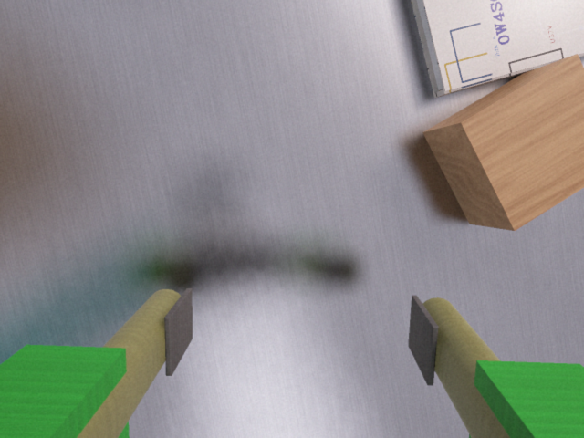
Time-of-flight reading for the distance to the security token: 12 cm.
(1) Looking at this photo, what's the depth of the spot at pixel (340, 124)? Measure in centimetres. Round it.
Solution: Somewhere near 20 cm.
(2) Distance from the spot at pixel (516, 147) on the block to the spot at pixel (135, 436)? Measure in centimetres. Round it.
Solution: Somewhere around 19 cm.
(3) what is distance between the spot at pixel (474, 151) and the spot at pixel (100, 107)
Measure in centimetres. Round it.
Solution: About 14 cm apart.
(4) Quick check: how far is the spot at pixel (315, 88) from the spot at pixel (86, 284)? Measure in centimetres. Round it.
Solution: Somewhere around 12 cm.
